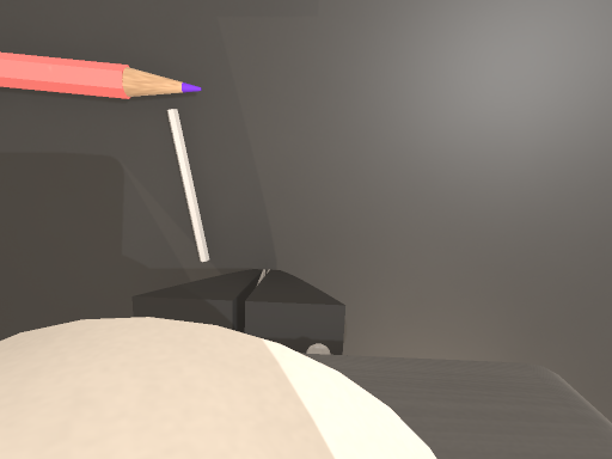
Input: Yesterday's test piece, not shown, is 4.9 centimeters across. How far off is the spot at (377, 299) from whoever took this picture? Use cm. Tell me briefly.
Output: Estimated at 13.5 centimeters.
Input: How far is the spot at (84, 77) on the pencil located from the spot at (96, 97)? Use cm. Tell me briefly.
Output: Around 1 centimeter.
